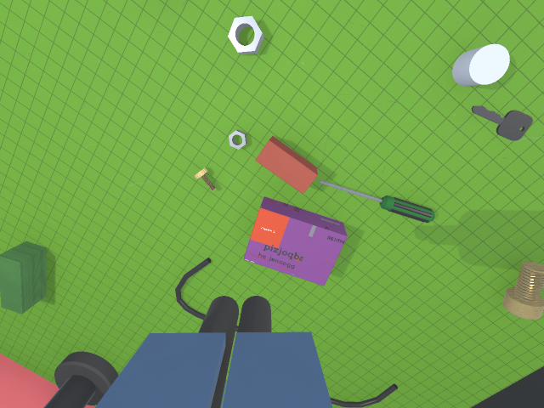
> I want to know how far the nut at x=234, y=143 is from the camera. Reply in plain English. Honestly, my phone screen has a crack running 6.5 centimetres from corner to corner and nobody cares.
Maybe 27.7 centimetres.
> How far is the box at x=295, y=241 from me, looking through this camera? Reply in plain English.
That's 27.6 centimetres.
